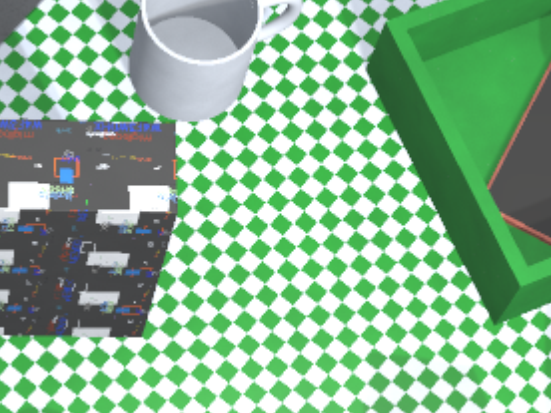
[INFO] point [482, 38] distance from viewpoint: 5.8 feet
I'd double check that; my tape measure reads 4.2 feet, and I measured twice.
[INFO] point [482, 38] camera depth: 4.2 feet
